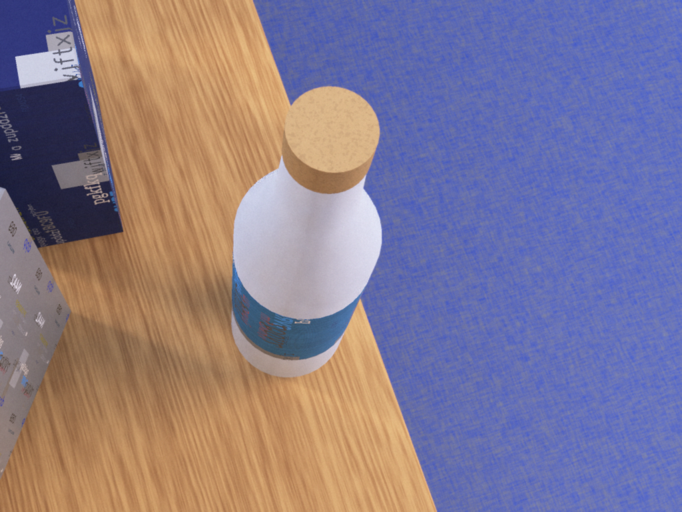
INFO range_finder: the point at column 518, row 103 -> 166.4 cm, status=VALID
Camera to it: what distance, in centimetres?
166.4 cm

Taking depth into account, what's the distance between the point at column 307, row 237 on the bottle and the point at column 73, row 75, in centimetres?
About 12.9 cm

